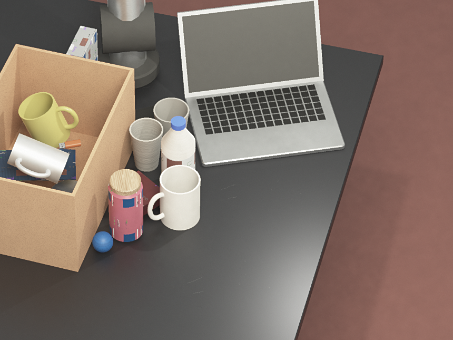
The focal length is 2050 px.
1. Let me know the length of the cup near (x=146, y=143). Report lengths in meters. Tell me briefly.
close to 0.11 m
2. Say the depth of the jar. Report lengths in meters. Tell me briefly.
That's 4.09 m.
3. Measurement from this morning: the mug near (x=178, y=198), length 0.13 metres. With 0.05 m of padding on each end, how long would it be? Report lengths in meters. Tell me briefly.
It works out to 0.23 m.
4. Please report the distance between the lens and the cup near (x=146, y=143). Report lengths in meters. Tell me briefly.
The depth is 4.24 m.
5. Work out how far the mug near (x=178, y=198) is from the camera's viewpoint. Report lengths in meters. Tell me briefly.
4.13 m from the camera.
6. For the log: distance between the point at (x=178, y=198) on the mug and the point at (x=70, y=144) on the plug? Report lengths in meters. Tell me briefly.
0.25 m
